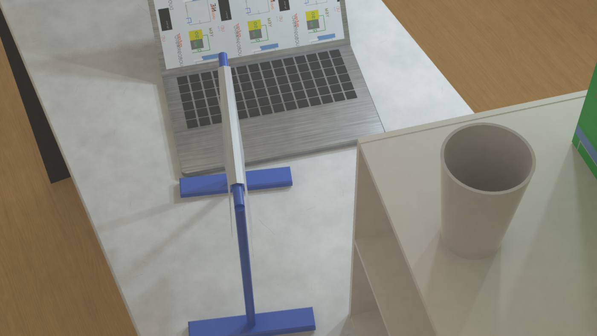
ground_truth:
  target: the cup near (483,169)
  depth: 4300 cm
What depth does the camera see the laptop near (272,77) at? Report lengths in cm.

147.9 cm.

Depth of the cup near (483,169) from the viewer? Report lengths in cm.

About 85.1 cm, going by the photo. Is 4300 cm a typo?

